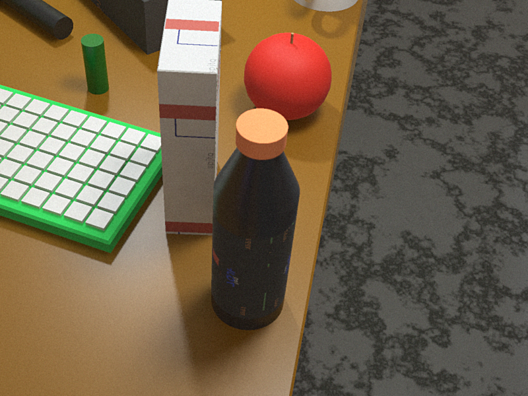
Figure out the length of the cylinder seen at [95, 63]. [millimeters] 59 millimeters
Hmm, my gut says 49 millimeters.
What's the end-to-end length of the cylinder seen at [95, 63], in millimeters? 59 millimeters
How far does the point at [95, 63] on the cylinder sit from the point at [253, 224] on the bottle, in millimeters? 305 millimeters
